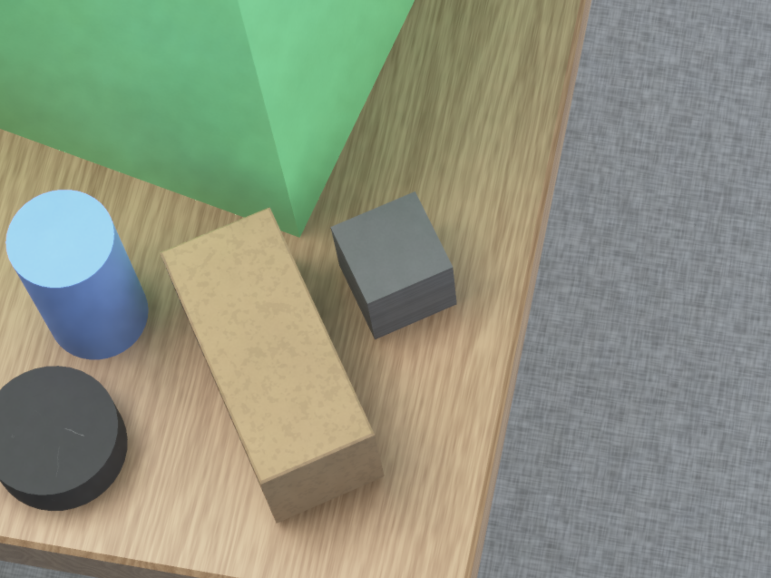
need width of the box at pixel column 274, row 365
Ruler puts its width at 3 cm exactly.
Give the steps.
True size = 3.0 cm, as given
So the width is 3.0 cm.
